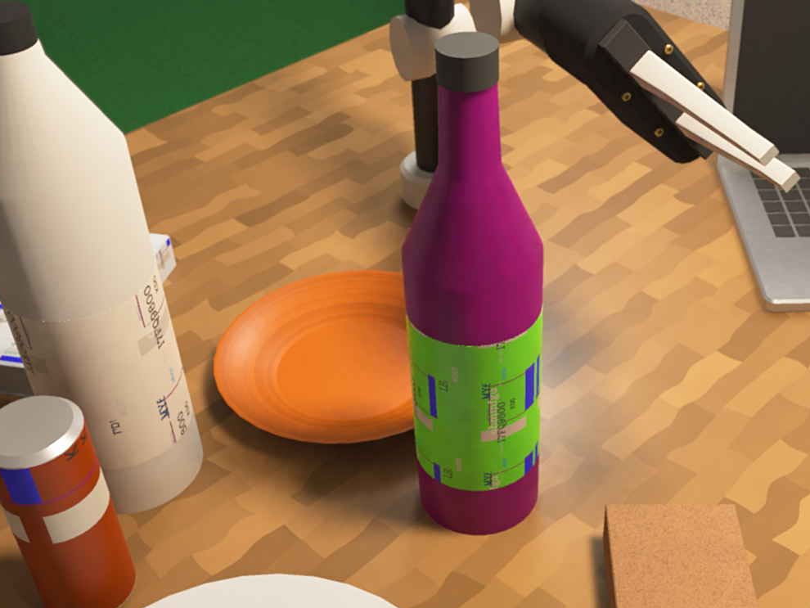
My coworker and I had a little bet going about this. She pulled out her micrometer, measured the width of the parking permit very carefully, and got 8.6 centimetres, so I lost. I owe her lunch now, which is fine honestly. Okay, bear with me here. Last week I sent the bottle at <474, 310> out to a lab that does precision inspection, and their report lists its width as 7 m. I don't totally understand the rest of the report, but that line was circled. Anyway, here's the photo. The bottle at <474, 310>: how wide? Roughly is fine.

It looks closer to 7 centimetres, so I'd double-check that 7 m.

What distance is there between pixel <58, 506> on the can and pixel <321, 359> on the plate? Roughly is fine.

27 centimetres.

